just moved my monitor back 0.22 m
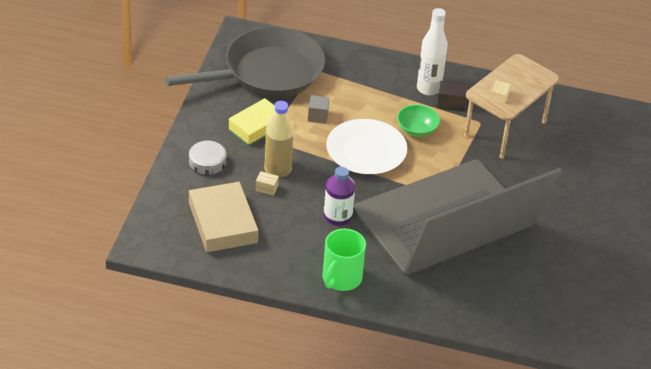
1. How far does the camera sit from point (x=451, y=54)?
It's 5.59 m away.
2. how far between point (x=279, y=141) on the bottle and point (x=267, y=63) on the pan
I'd say 0.41 m.
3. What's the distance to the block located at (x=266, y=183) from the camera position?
3.8 m, roughly.
